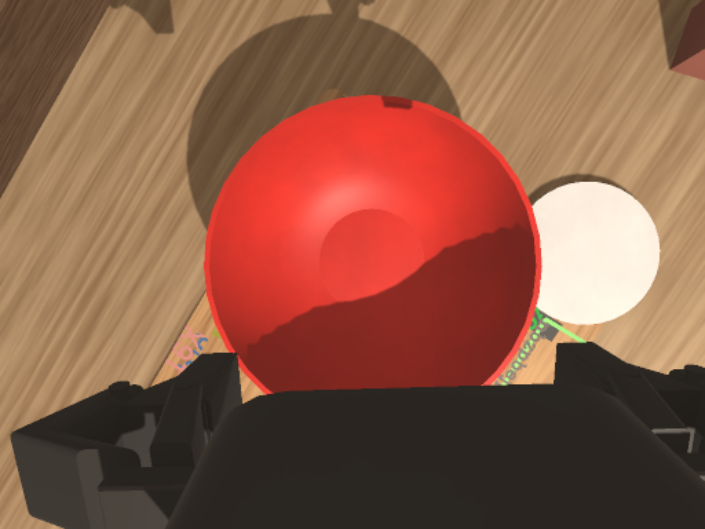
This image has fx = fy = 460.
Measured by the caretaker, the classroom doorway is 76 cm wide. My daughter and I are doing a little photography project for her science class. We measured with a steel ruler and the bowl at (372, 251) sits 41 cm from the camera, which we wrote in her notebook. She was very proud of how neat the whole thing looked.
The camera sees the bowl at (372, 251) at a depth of 41 cm.
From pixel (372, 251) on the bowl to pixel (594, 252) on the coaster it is 19 cm.
